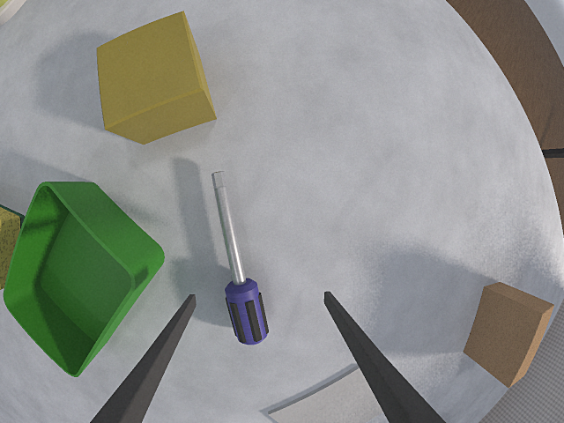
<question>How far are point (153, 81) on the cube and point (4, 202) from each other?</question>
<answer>21.9 centimetres</answer>
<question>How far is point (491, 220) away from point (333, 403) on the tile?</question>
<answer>About 24.9 centimetres apart.</answer>
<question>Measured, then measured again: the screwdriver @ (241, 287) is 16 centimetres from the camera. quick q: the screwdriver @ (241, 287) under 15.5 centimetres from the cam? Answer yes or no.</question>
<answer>no</answer>
